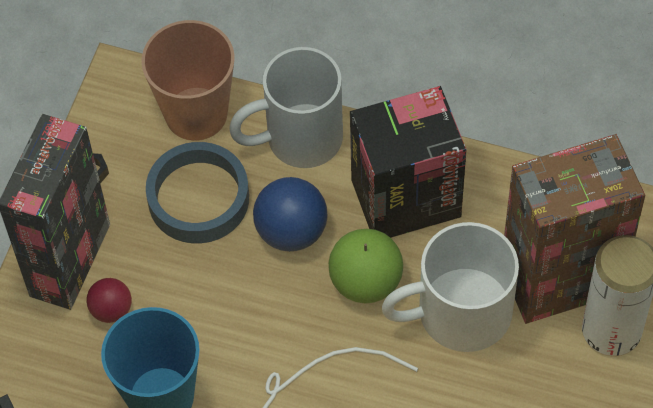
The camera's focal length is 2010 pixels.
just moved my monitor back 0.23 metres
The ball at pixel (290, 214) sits 1.76 metres from the camera.
